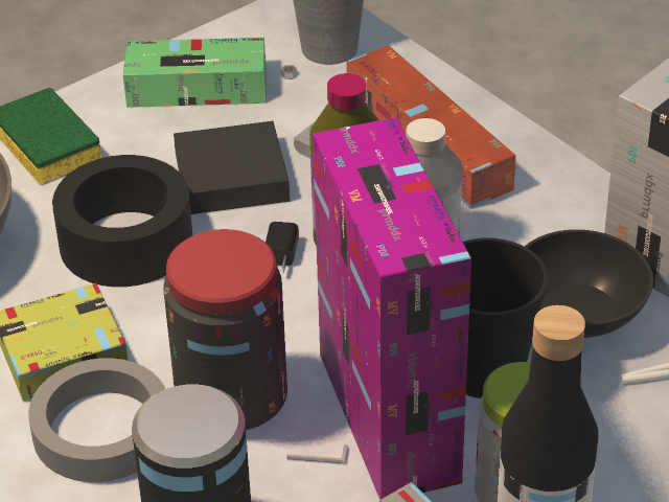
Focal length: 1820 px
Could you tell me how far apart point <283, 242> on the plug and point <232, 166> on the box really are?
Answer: ~10.2 cm
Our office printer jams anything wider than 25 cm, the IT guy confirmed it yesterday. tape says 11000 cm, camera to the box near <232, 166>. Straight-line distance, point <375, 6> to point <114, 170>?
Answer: ~157.5 cm
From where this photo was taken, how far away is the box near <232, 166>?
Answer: That 11000 cm doesn't fit this picture. I'd estimate 152 cm.
